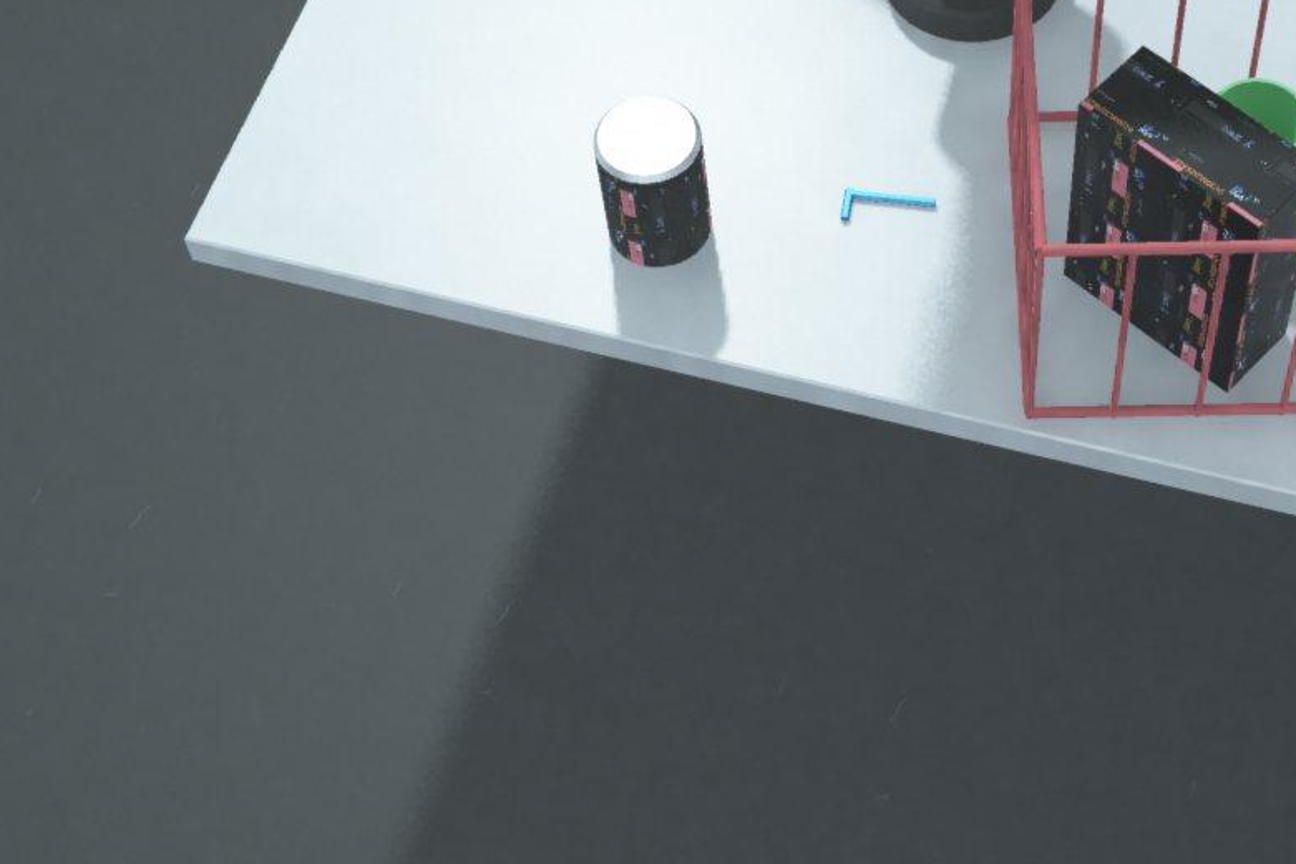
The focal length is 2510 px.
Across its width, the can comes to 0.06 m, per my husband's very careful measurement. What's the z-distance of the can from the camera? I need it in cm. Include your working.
Real size = 6.0 cm (given)
Edges: (602, 190), (705, 173)
Apparent size = sqrt((705 - 602)^2 + (190 - 173)^2) = 104 px
Depth = focal length * real size / apparent size = 2510 * 6.0 / 104 = 144.8 cm
